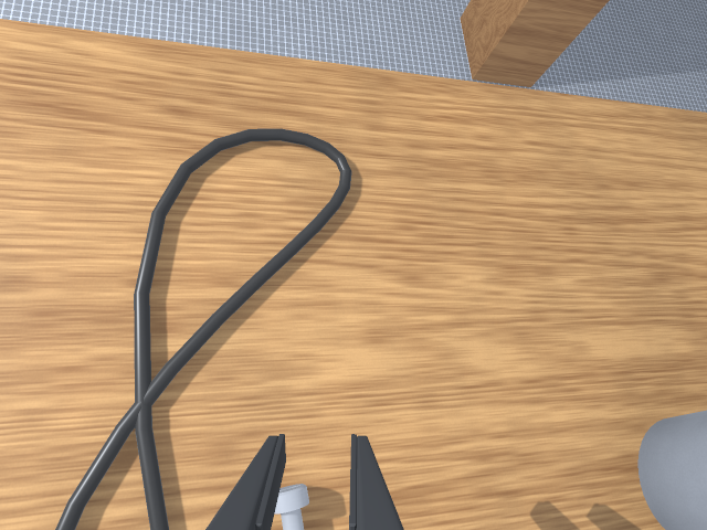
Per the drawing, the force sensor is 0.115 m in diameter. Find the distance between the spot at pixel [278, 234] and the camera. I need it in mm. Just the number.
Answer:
221
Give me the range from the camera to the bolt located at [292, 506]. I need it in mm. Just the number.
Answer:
171
